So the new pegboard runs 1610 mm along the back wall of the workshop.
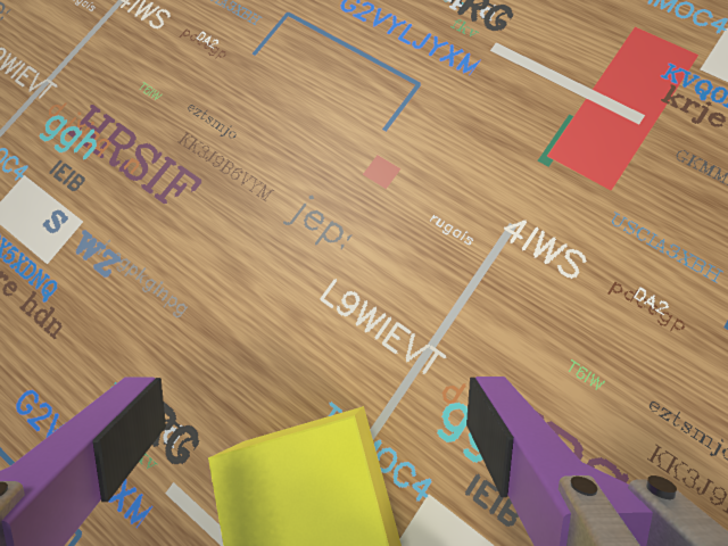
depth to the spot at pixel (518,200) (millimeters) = 224
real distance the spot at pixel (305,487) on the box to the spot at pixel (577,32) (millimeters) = 289
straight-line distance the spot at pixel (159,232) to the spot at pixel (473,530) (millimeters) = 232
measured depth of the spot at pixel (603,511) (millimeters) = 70
